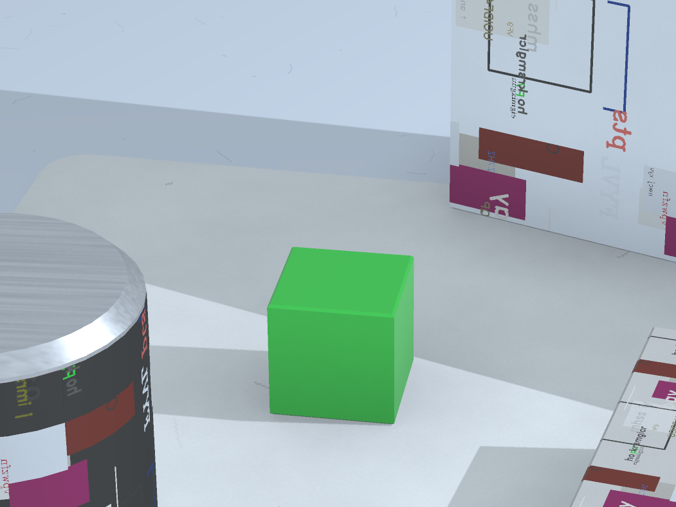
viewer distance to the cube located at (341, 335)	73.2 cm.
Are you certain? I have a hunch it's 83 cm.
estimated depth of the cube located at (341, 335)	73.2 cm.
